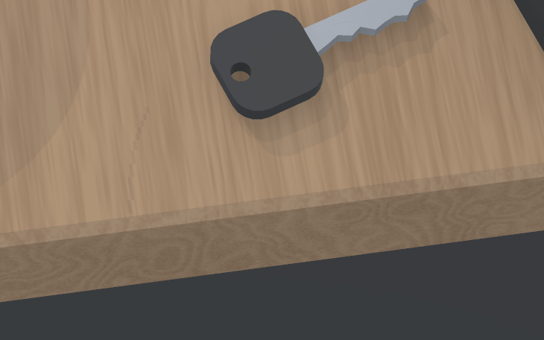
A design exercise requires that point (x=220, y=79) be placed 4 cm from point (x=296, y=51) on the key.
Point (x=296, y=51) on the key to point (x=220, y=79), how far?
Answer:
roughly 1.5 cm
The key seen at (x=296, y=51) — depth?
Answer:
roughly 55.6 cm
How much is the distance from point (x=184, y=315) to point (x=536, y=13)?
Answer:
roughly 83.8 cm
